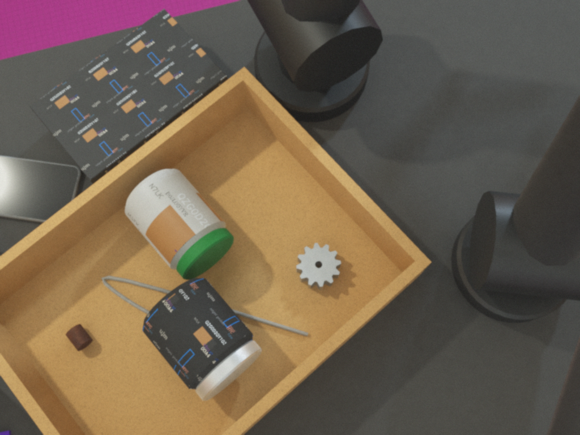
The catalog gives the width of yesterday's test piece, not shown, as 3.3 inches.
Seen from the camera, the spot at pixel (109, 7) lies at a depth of 67 inches.
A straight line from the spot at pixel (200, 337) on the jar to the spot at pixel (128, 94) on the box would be 11.5 inches long.
